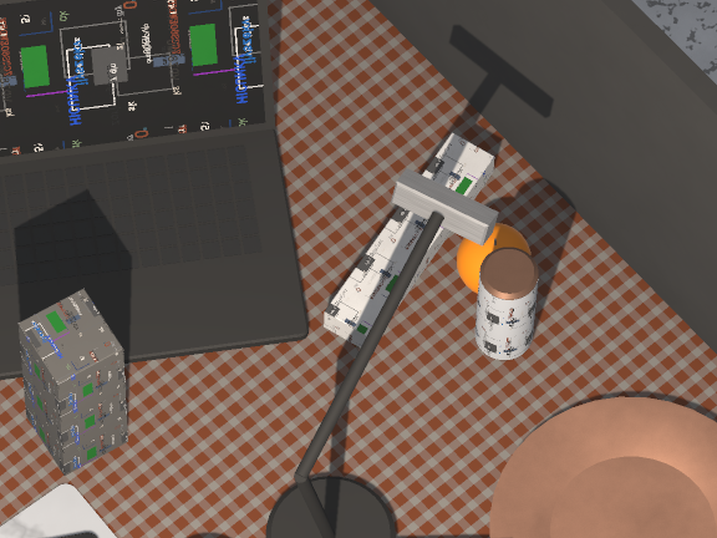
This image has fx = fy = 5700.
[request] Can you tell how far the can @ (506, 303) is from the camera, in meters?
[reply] 5.12 meters.
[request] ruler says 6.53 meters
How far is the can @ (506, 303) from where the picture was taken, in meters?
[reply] 6.53 meters.
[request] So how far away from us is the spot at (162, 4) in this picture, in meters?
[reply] 6.63 meters.
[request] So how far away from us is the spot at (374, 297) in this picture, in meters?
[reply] 6.66 meters.
